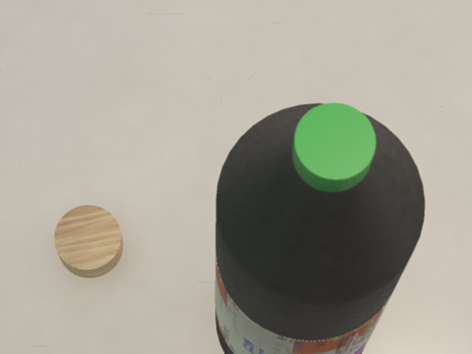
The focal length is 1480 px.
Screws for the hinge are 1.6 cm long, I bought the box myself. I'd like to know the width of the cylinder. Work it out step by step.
Distance from the camera ≈ 83.2 cm
Endpoints: (57, 251), (120, 230)
Size in the image = √((120 − 57)² + (251 − 230)²) = 66 px
Actual size = distance from the camera × size in the image ÷ focal length = 83.2 × 66 ÷ 1480 = 3.7 cm
